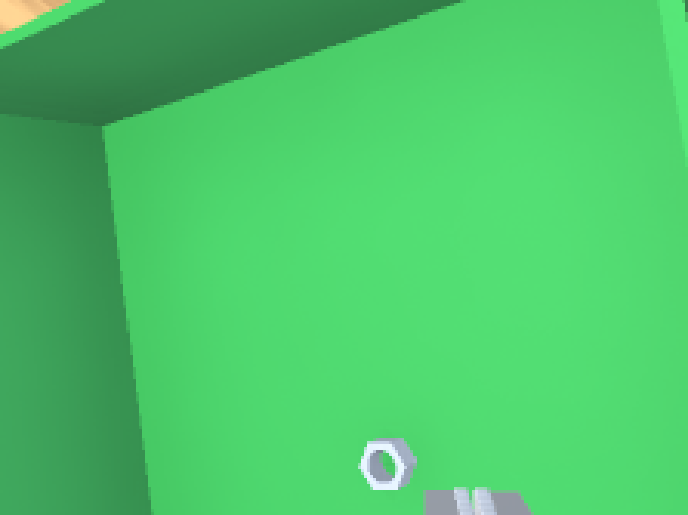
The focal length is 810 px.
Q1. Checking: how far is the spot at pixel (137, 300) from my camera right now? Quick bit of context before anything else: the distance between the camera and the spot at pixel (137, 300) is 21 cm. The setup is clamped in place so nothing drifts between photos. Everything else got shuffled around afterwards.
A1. 21 cm

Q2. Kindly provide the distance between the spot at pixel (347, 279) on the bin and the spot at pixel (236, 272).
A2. 3.1 cm

